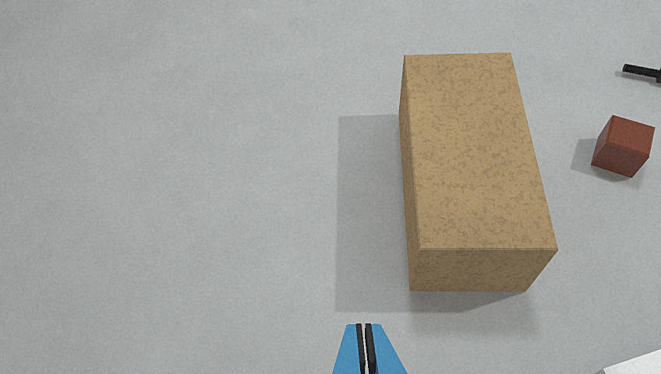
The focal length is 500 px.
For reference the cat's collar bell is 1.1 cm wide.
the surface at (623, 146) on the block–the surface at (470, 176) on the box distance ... 11 cm
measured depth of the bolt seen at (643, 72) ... 34 cm
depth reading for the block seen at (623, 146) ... 29 cm
